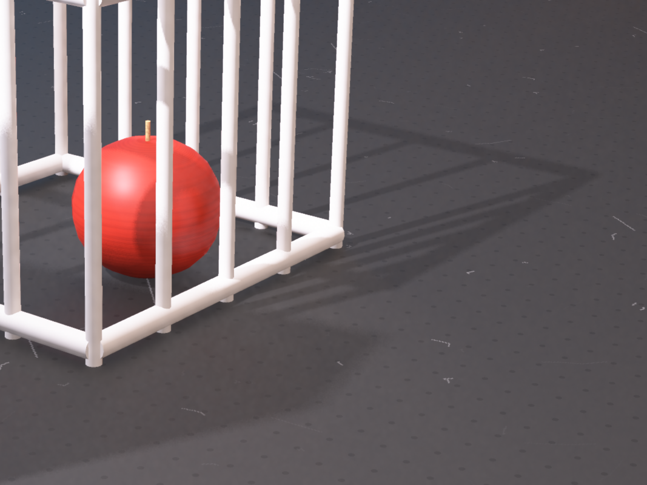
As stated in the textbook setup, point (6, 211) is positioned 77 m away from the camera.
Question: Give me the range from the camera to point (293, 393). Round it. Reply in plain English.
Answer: I'd estimate 75 cm.

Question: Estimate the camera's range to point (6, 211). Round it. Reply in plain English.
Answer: I think there's been a mix-up: it looks like 77 cm, not 77 m.

